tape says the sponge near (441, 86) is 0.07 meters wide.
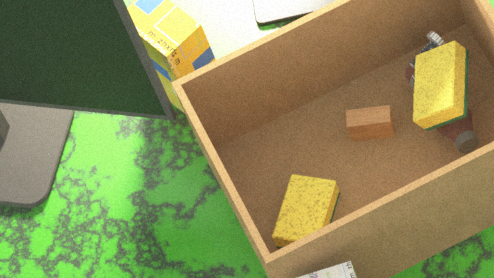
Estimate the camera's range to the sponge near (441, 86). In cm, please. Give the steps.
Physical size = 7.0 cm (given)
Opposite edges: (414, 85), (467, 86)
Size in pixels = √((467 − 414)² + (86 − 85)²) = 53 px
Focal length ≈ 2350 px
Distance = focal length × physical size / size in pixels = 2350 × 7.0 / 53 = 310.4 cm
